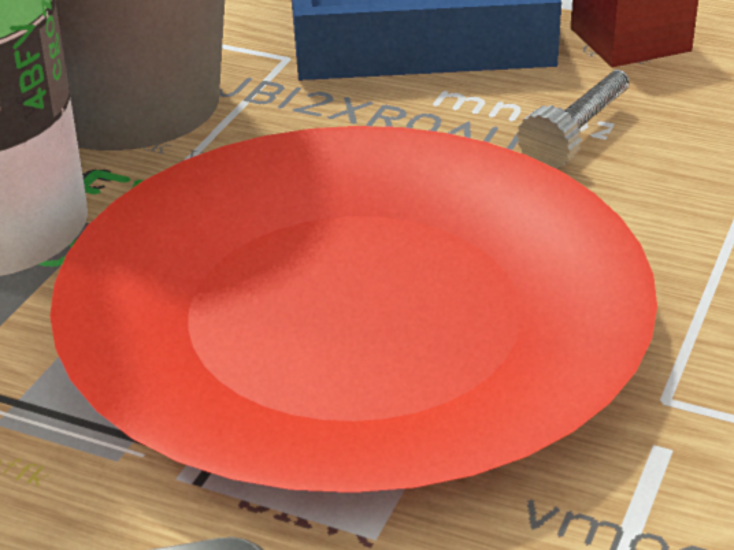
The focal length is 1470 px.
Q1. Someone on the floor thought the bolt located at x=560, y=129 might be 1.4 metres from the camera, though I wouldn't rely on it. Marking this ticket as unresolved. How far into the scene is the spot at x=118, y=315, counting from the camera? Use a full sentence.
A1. Measured from the camera, the spot at x=118, y=315 is 0.388 metres away.

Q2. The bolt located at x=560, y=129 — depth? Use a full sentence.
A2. The bolt located at x=560, y=129 has a depth from the camera of 0.451 metres.

